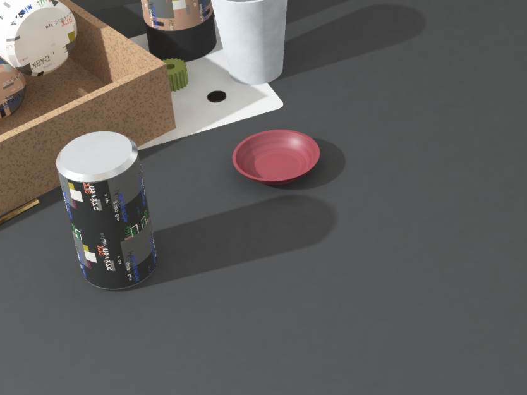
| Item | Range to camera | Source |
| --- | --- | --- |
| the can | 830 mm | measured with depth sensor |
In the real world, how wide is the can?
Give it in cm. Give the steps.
Distance = 83.0 cm, as given
Edges: (70, 220), (146, 201)
Apparent size = √((146 − 70)² + (220 − 201)²) = 78 px
Focal length ≈ 1070 px
True size = distance × apparent size ÷ focal length = 83.0 × 78 ÷ 1070 = 6.1 cm
